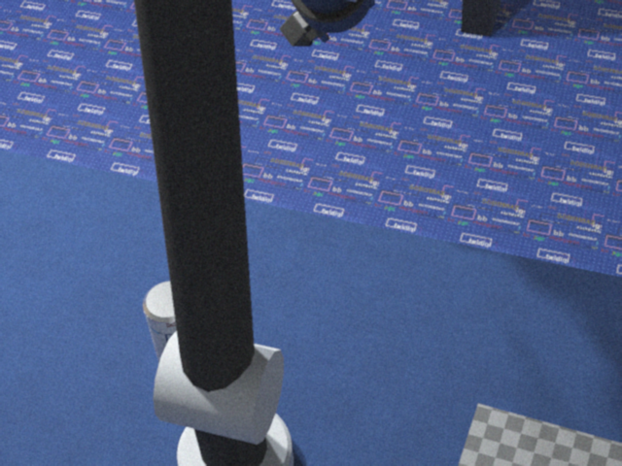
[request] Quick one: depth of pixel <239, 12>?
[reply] 277.6cm
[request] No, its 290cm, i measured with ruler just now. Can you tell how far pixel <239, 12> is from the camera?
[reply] 290cm
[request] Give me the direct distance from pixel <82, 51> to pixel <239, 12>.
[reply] 41.2cm
